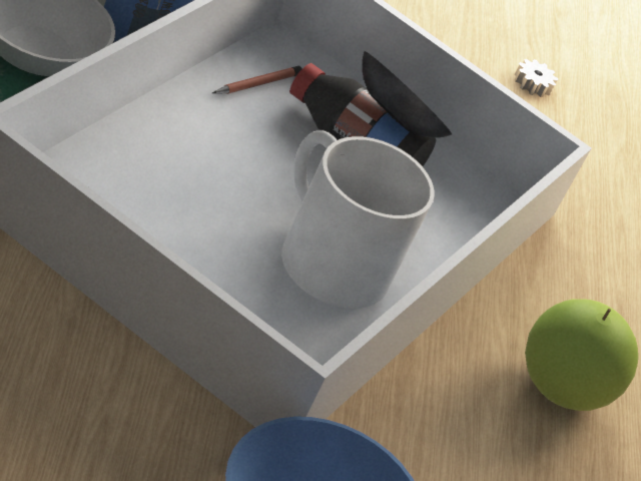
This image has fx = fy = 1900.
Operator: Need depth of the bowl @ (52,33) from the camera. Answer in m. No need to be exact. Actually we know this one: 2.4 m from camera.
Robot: 2.4
